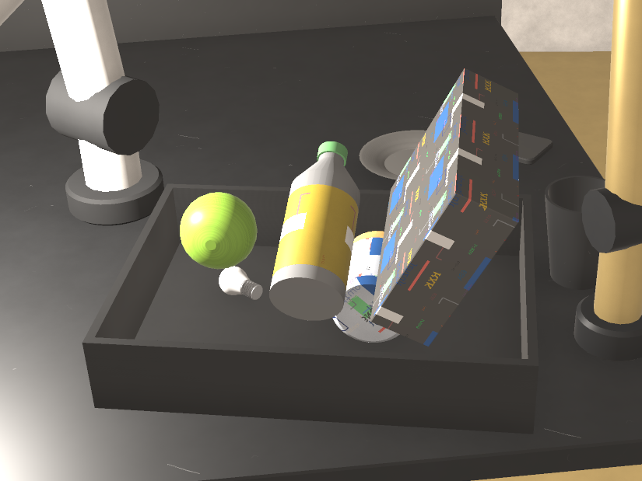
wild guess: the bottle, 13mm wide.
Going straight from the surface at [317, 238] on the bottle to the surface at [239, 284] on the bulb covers 159mm.
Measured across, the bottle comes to 68mm.
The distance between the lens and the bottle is 1026mm.
